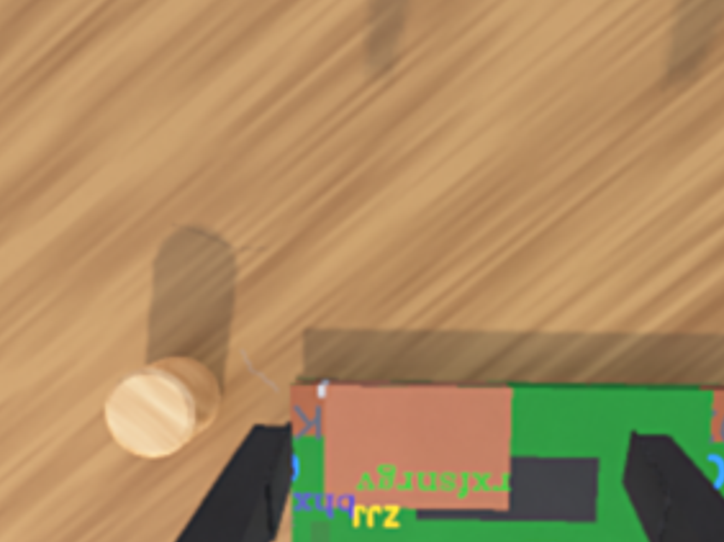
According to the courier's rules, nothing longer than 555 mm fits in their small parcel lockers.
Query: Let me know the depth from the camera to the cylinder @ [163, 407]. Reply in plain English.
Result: The camera is separated from the cylinder @ [163, 407] by 173 mm.
